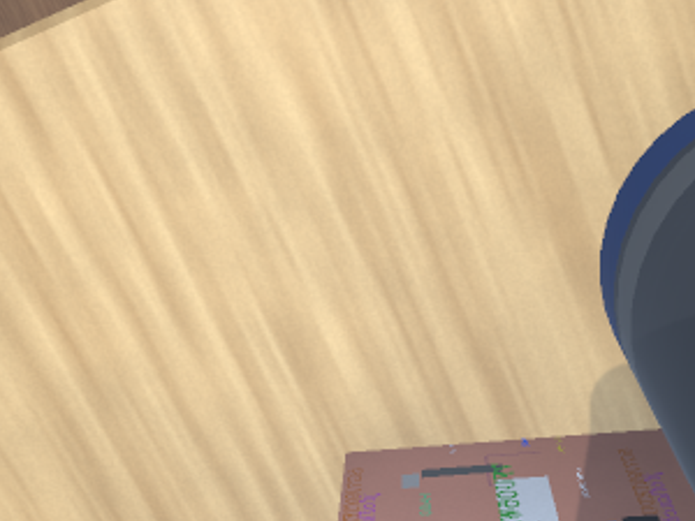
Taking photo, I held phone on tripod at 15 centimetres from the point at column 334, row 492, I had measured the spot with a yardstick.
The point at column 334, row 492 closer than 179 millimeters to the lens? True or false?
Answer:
True.
